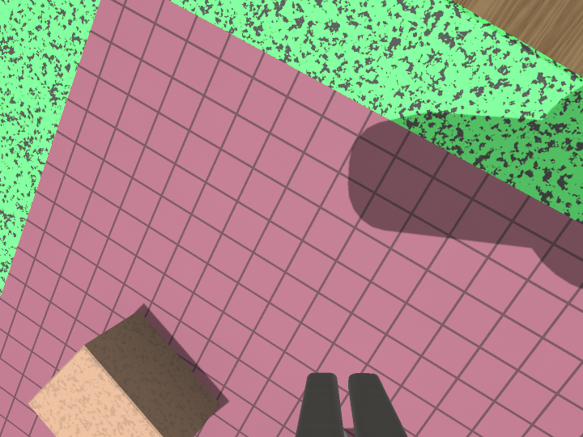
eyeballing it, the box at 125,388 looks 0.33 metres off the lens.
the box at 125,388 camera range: 0.24 metres
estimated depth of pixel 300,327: 0.26 metres
